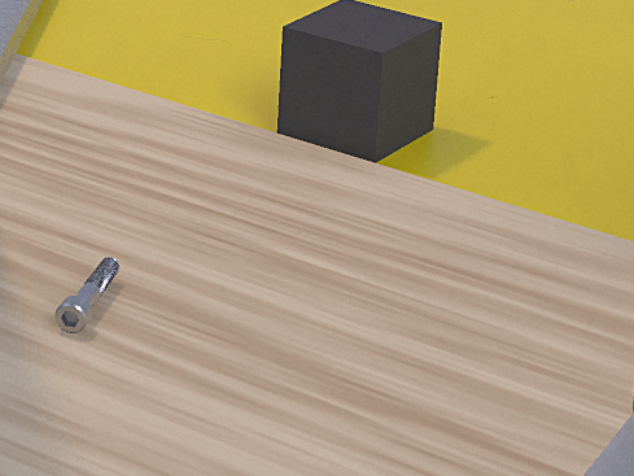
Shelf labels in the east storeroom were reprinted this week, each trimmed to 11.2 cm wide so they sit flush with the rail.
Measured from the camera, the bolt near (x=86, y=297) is 52.7 cm away.
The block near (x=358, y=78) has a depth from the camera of 62.2 cm.
